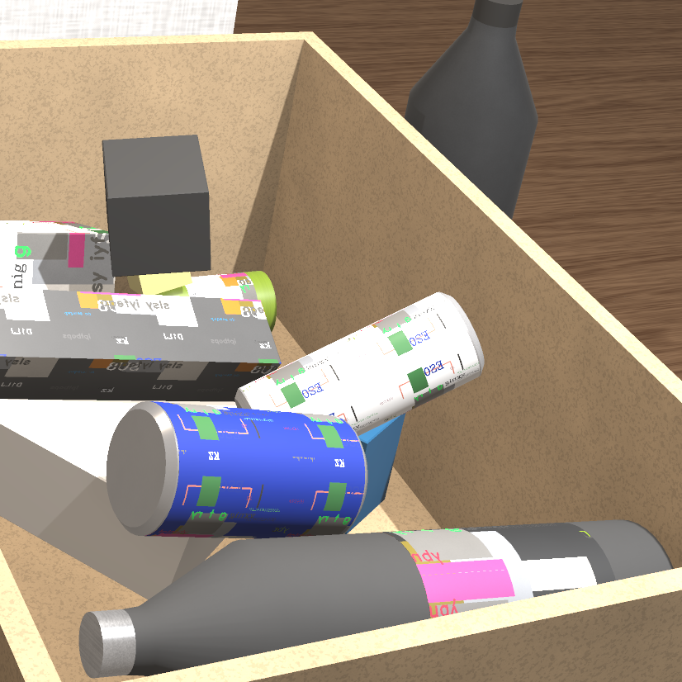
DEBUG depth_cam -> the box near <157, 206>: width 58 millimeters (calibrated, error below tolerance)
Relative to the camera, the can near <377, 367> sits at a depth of 877 millimeters.
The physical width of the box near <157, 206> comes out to 58 millimeters.
